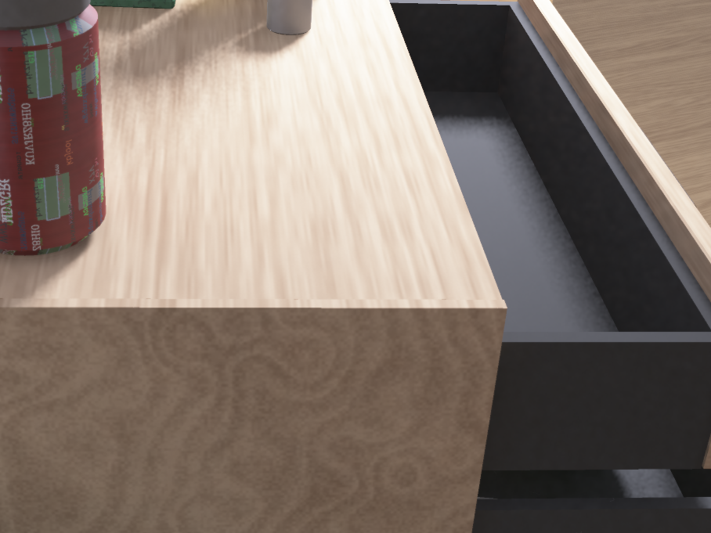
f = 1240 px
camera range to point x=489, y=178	84 cm.
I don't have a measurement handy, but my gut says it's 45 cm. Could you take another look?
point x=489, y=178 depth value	84 cm.
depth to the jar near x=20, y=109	49 cm.
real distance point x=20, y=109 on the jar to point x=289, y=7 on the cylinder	31 cm.
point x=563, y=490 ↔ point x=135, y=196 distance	31 cm.
